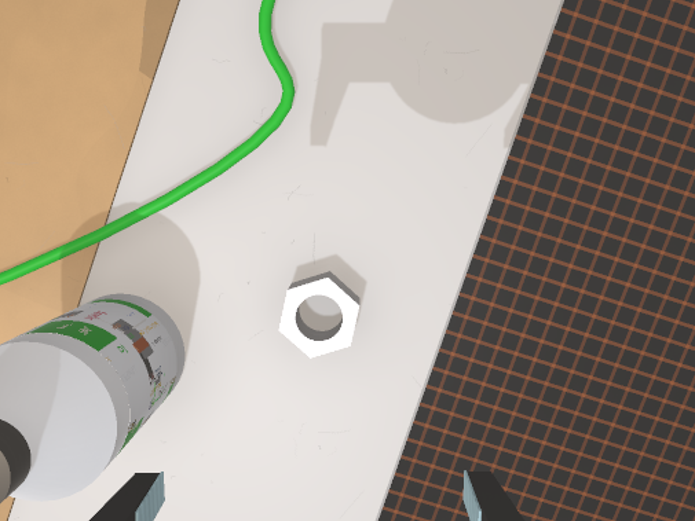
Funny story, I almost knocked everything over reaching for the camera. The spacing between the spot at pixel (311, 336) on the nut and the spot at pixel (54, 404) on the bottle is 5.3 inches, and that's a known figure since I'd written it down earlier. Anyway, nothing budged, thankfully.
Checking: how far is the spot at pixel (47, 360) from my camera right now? approximately 9.5 inches
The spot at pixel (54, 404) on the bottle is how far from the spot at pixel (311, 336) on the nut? 5.3 inches
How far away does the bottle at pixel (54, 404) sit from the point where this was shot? approximately 9.2 inches
